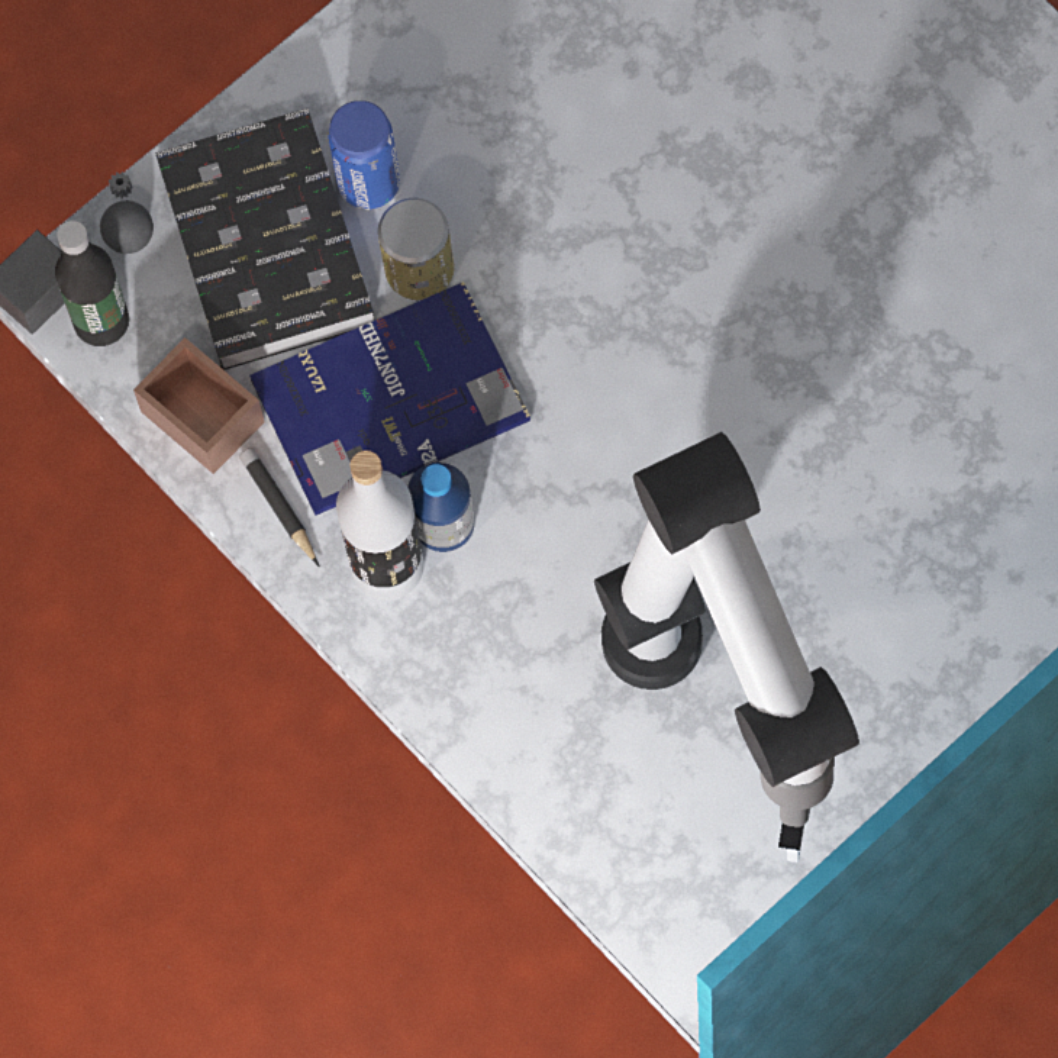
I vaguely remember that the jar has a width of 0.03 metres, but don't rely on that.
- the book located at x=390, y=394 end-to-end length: 0.25 metres
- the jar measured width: 0.06 metres
